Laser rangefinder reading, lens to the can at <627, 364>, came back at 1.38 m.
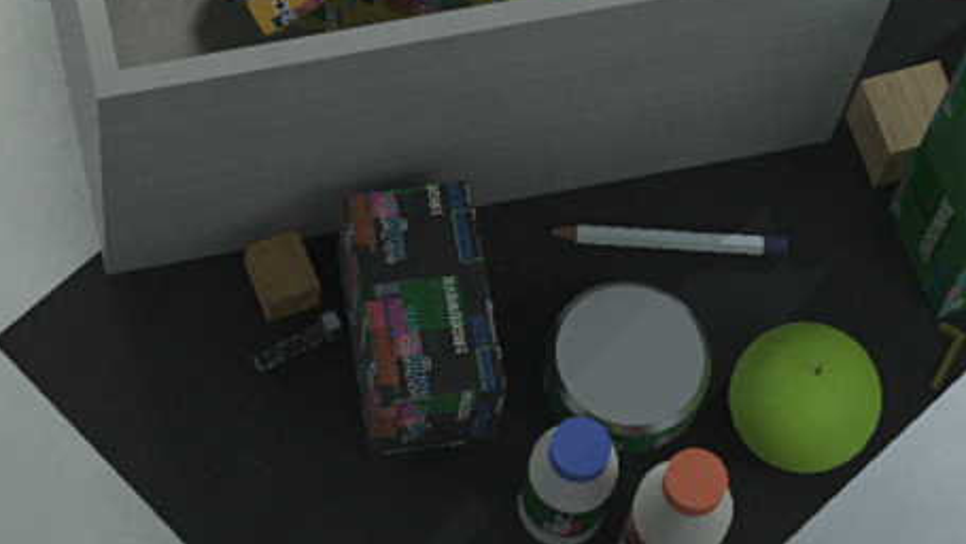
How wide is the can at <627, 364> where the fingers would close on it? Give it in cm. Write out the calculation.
Distance from the camera ≈ 138.0 cm (from the question)
Opposite edges: (553, 327), (699, 401)
Apparent size = √((699 - 553)² + (401 - 327)²) = 164 px
Focal length ≈ 3300 px
Actual size = distance from the camera · apparent size / focal length = 138.0 · 164 / 3300 = 6.9 cm
